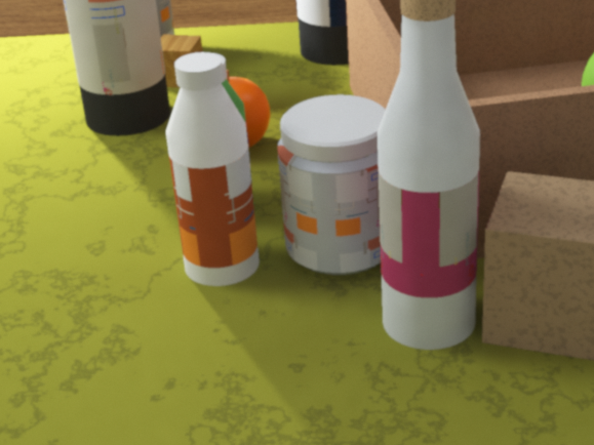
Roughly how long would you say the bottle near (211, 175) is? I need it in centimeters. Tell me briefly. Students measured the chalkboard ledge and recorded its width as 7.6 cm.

close to 16.2 centimeters

